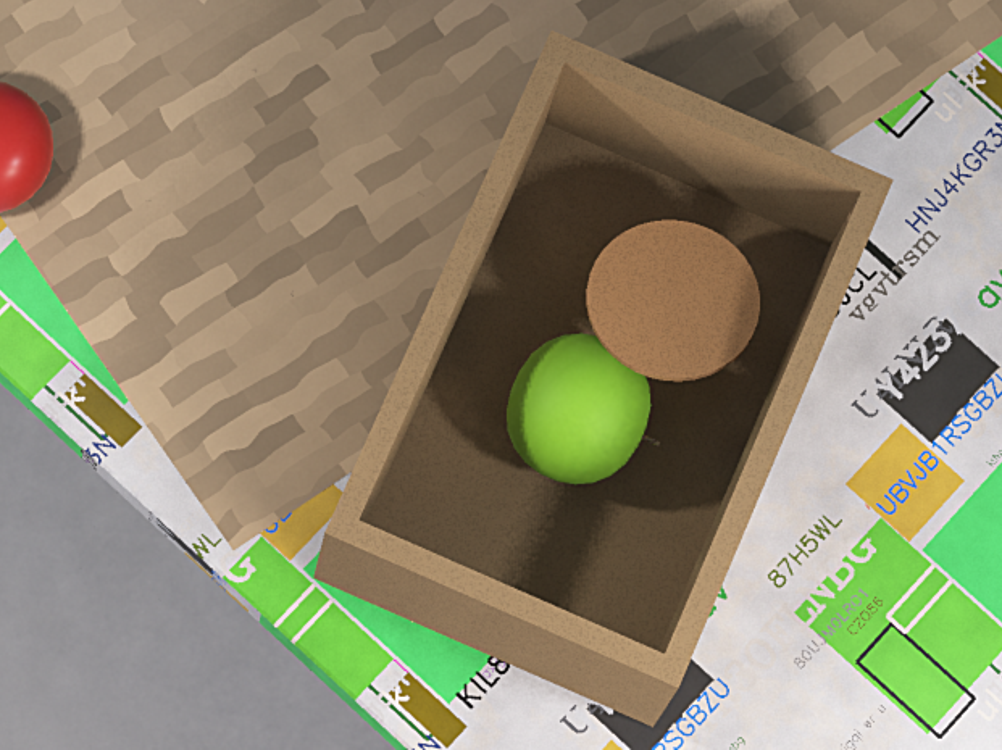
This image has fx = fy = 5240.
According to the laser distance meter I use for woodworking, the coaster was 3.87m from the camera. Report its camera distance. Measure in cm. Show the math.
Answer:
Distance from the camera = 387.0 cm (as stated)
No estimate is needed, so the answer is 387.0 cm.
